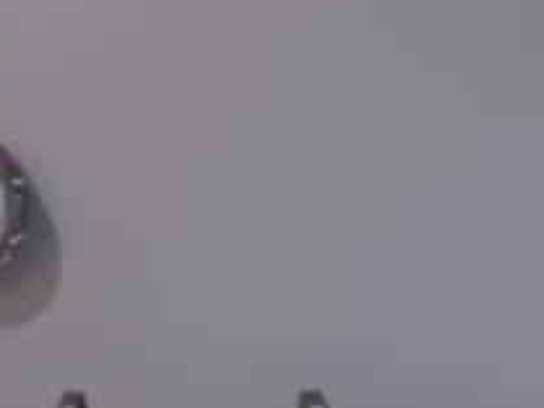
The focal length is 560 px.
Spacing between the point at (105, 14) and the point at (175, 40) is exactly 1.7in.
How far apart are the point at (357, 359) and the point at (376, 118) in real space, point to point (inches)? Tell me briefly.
5.6in
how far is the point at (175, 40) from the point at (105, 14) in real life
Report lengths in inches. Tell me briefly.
I get 1.7in.
